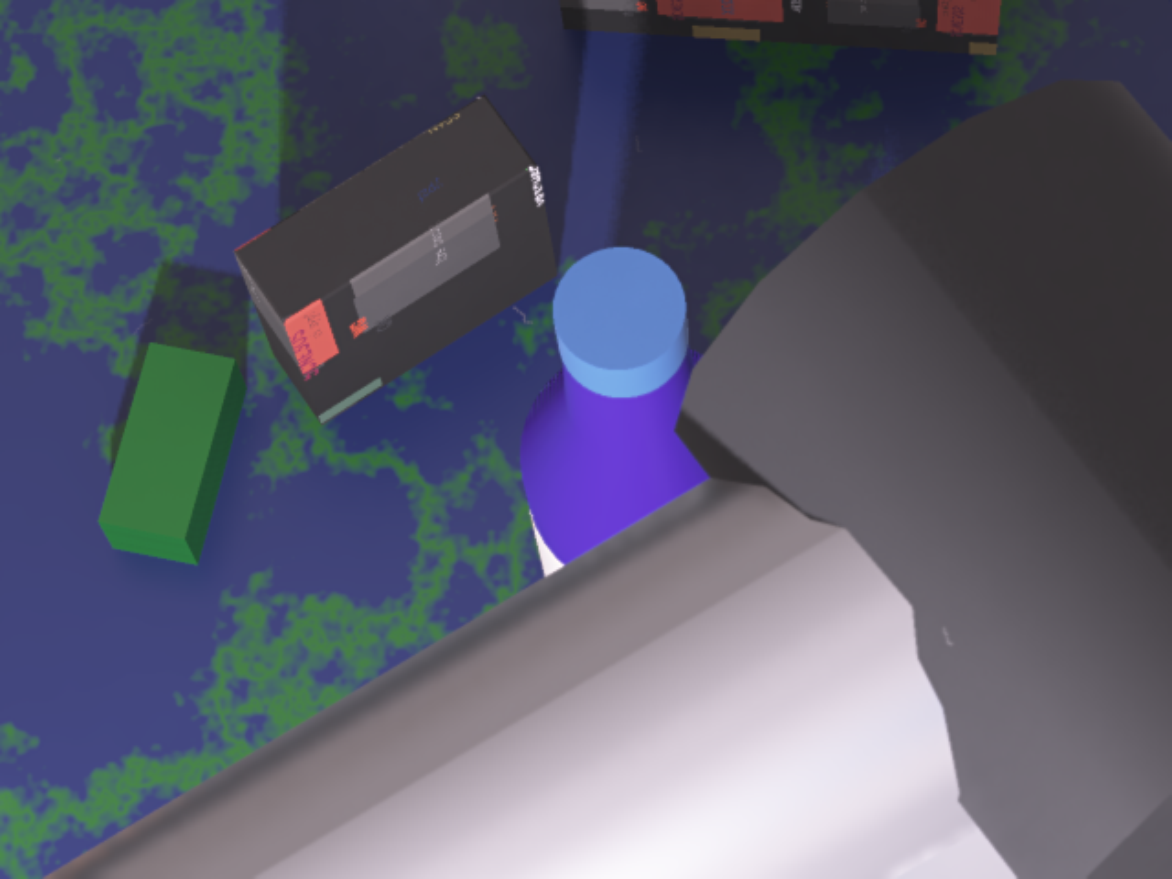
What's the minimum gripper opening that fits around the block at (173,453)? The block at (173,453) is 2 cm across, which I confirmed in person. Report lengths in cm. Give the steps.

True span ≈ 2.0 cm (given)
So the width is 2.0 cm.
